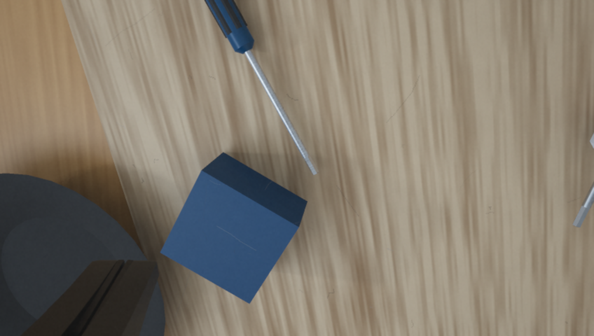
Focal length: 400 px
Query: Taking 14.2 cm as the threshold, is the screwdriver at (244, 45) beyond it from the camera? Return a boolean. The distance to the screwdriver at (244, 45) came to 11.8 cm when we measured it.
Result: False
